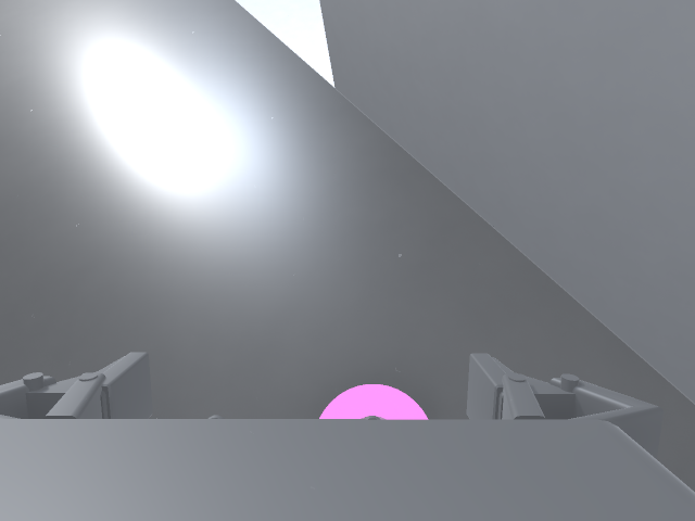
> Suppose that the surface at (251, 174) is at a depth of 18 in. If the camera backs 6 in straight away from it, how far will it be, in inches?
24 in
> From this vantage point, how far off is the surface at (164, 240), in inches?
16.8 in
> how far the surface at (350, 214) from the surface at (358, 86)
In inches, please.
45.5 in
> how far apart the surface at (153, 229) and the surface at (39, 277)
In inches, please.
4.7 in
